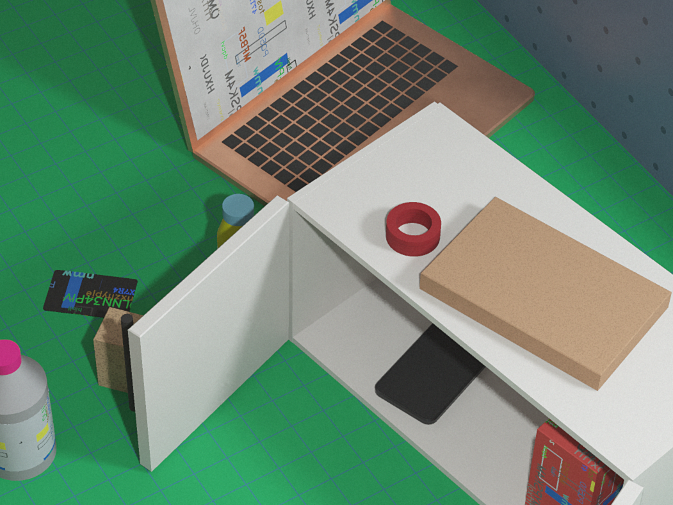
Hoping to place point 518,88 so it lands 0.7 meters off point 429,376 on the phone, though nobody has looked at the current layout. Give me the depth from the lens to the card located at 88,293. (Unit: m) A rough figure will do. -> 2 meters
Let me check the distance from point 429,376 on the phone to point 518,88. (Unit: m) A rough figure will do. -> 0.4 meters
